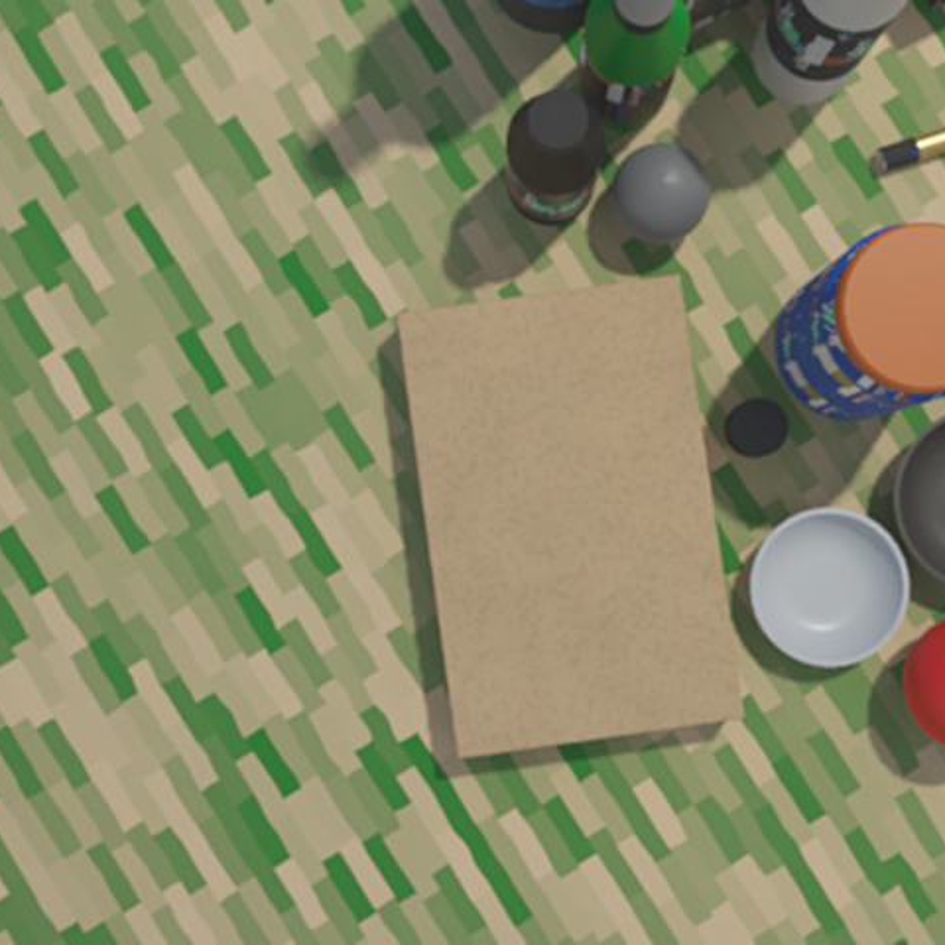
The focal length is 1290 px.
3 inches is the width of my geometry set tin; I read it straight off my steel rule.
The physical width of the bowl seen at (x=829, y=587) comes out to 4 inches.
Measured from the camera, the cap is 29 inches away.
